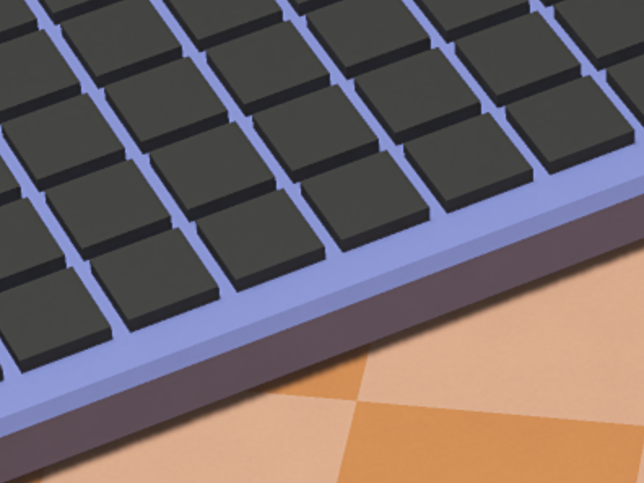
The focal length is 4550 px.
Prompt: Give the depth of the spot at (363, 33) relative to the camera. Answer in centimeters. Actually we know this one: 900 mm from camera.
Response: The stated value is 90 centimeters.

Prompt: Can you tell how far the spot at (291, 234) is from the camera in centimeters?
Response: Depth: 85.9 centimeters.

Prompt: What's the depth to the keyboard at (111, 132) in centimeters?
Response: The depth is 88.4 centimeters.

